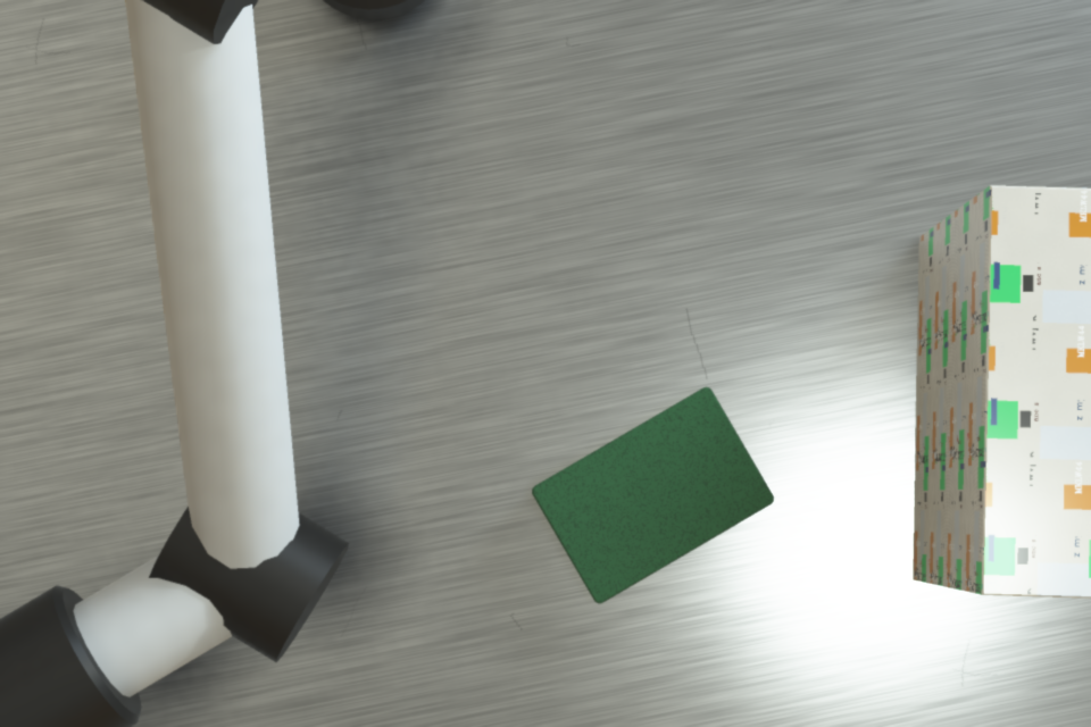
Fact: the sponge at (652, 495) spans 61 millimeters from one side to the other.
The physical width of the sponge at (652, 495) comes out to 61 millimeters.
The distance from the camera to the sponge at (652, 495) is 1256 millimeters.
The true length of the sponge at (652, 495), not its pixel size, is 94 millimeters.
